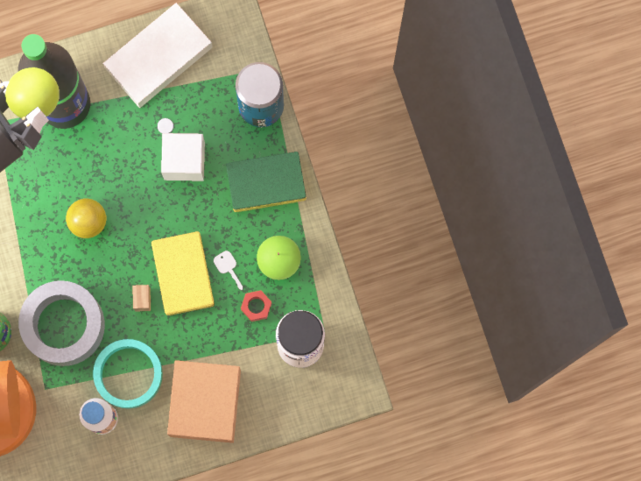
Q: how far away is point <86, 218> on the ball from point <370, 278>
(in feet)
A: About 3.2 ft apart.
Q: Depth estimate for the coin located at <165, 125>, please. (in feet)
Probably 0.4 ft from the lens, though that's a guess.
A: 8.4 ft, roughly.
